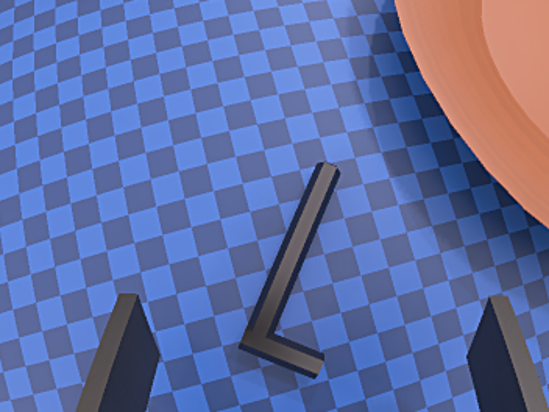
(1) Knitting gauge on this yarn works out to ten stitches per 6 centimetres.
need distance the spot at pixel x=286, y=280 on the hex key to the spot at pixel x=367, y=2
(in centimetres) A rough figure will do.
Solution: 10 centimetres
